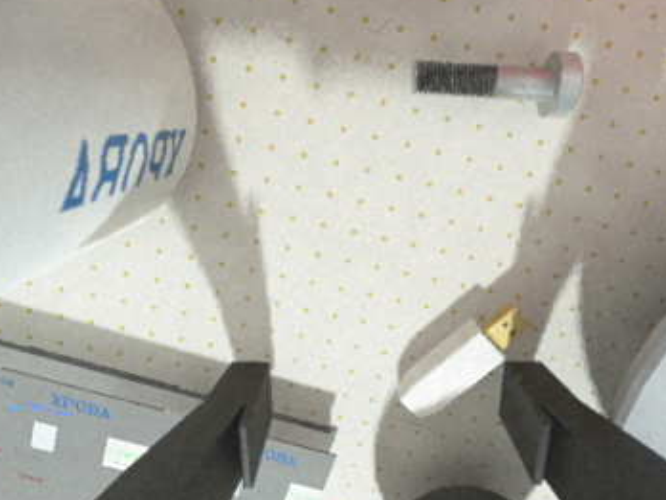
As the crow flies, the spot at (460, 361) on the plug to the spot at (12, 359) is 13 cm.
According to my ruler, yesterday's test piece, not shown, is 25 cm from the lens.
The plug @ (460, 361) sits 14 cm from the camera.
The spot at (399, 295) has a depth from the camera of 14 cm.
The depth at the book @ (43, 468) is 15 cm.
